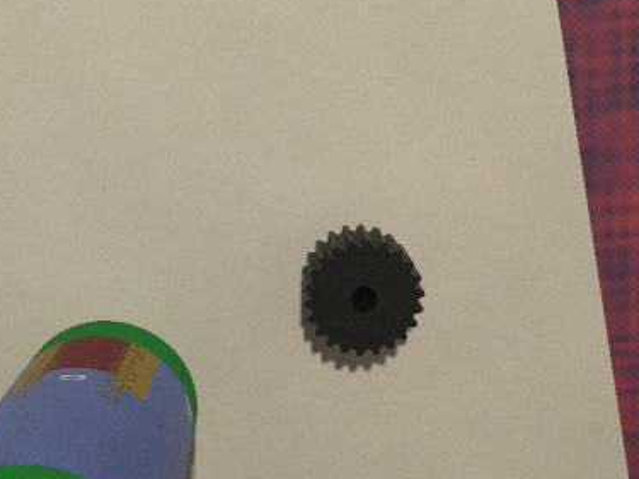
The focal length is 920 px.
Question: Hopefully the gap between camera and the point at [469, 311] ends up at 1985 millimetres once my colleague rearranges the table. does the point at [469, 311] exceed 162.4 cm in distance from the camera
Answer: No.

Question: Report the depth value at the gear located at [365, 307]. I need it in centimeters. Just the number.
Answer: 24.9

